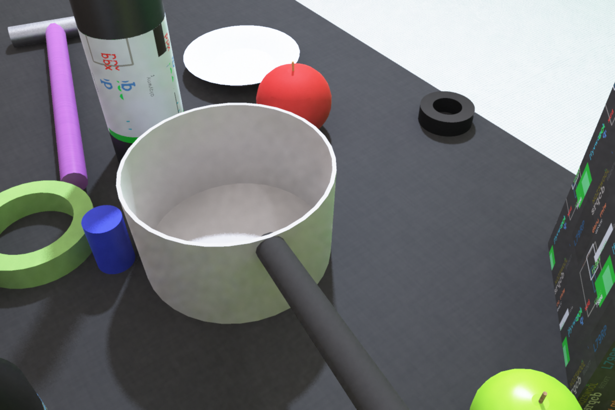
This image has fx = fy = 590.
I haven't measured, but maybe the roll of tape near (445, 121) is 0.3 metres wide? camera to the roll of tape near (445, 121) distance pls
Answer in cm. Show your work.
Real size ≈ 5.7 cm
Edges: (419, 108), (472, 119)
Size in the image = √((472 - 419)² + (119 - 108)²) = 54 px
Depth = focal length · real size / size in the image = 590 · 5.7 / 54 = 62.3 cm
